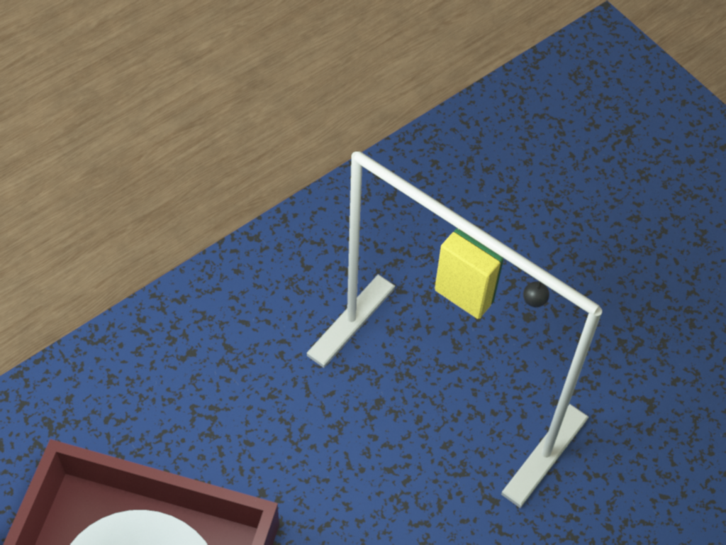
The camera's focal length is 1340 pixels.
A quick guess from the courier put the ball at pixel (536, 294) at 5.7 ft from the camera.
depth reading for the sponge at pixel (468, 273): 4.9 ft
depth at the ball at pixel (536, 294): 4.8 ft
